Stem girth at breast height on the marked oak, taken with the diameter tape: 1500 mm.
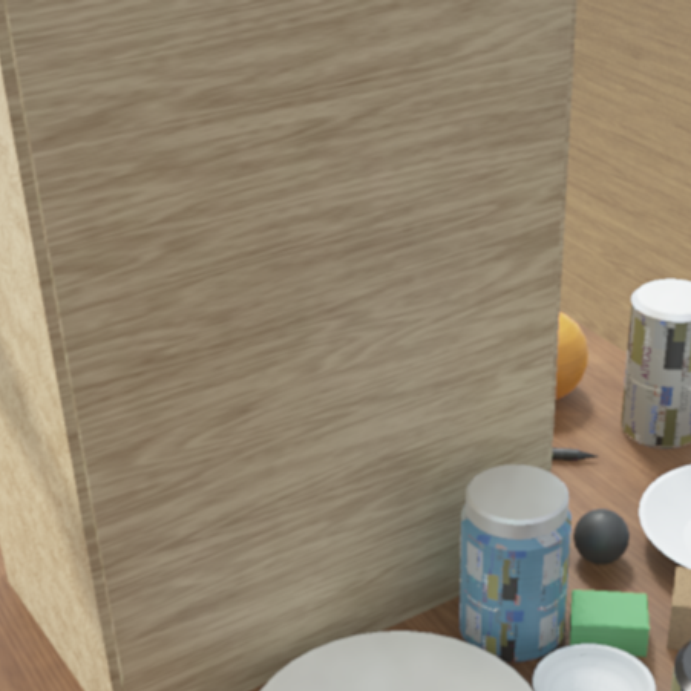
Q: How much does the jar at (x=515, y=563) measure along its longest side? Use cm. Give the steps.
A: Depth ≈ 87.5 cm
Endpoints: (512, 661), (517, 465)
Size in pixels = √((517 − 512)² + (661 − 465)²) = 196 px
Focal length ≈ 1360 px
Physical size = depth × size in pixels / focal length = 87.5 × 196 / 1360 = 12.6 cm
